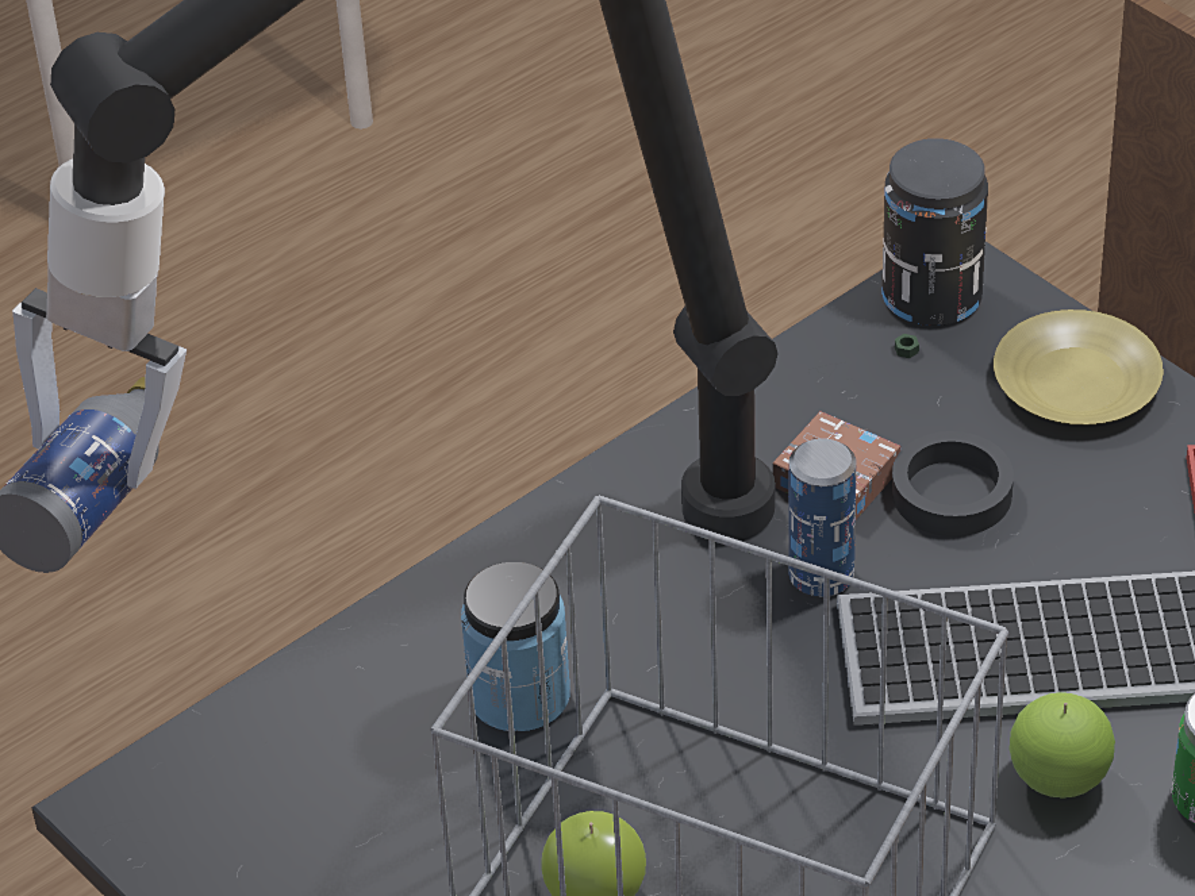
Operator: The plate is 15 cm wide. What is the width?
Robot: 15 cm
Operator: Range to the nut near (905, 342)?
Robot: 293 cm
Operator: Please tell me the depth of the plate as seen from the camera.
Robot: 291 cm
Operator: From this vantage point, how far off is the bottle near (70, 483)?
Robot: 228 cm
